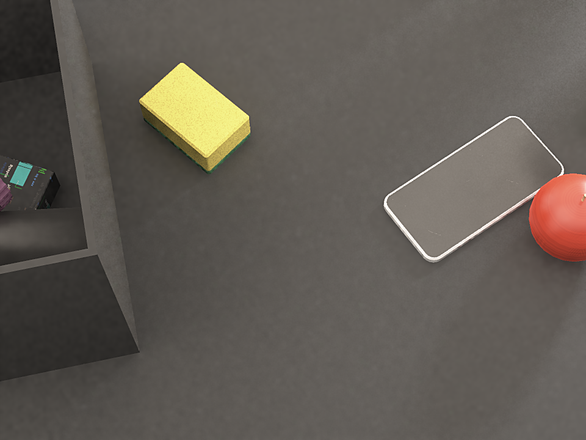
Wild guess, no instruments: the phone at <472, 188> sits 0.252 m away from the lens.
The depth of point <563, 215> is 0.959 m.
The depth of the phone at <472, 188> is 1.034 m.
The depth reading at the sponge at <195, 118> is 1.035 m.
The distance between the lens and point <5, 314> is 0.842 m.
